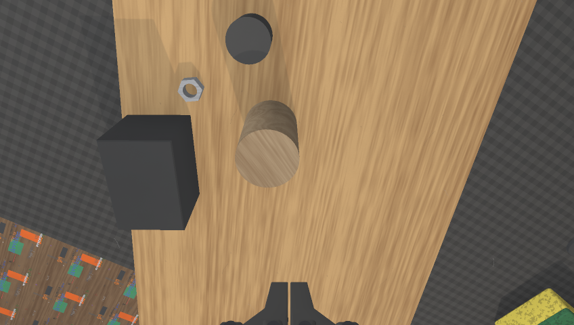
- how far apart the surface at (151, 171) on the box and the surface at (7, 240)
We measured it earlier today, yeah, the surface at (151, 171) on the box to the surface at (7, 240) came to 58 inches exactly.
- 58 inches
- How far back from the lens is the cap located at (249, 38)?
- ~10.2 inches
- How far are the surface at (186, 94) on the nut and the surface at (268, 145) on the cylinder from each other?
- ~3.9 inches
